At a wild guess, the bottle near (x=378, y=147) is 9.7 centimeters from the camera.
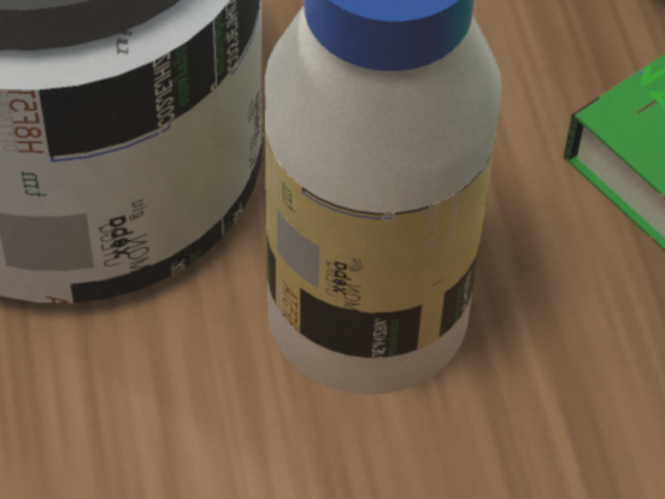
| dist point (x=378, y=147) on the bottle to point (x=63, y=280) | 9.4 centimeters |
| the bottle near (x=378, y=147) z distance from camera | 33.8 centimeters |
